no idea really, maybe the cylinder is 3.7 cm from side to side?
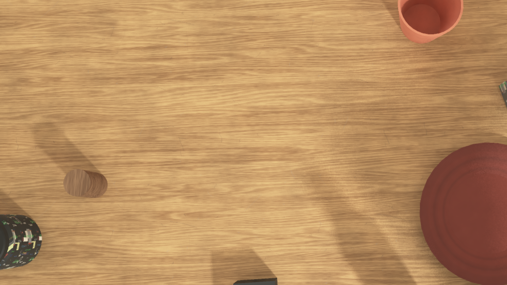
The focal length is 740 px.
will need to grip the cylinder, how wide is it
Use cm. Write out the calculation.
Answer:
Depth ~ 99.9 cm
Edge pixels: (83, 196), (87, 170)
Apparent size = sqrt((87 - 83)**2 + (196 - 170)**2) = 26 px
Real size = depth * apparent size / focal length = 99.9 * 26 / 740 = 3.5 cm
